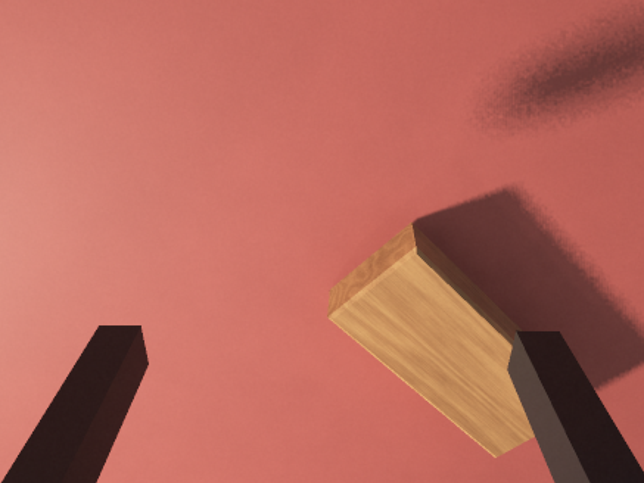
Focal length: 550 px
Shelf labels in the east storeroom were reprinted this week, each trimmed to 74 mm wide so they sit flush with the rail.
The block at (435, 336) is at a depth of 174 mm.
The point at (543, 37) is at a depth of 150 mm.
